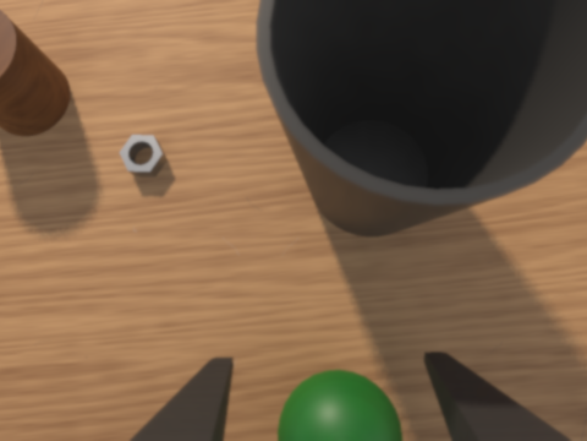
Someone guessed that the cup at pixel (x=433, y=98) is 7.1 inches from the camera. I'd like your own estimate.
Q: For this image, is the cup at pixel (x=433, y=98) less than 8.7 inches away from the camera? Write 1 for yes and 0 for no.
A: 1
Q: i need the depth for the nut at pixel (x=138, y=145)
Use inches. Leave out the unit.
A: 8.2
